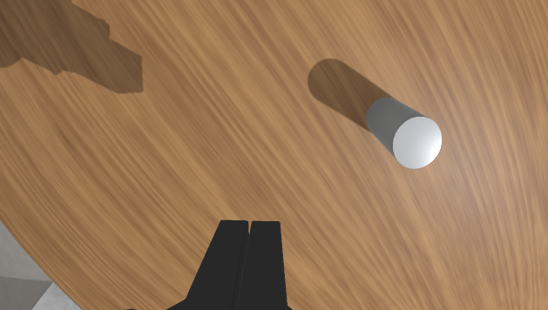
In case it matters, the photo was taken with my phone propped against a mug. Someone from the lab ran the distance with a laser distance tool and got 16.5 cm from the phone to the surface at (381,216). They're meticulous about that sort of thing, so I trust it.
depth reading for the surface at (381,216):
16.5 cm
